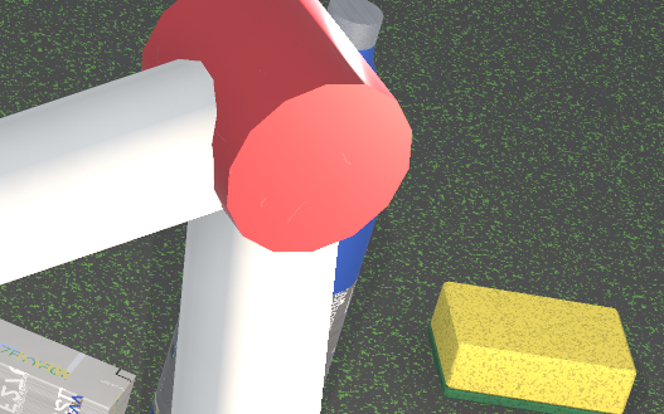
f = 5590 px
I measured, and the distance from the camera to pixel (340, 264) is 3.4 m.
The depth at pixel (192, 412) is 2.79 m.
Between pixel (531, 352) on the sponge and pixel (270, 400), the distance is 0.92 m.
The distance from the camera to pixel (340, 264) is 3.4 m.
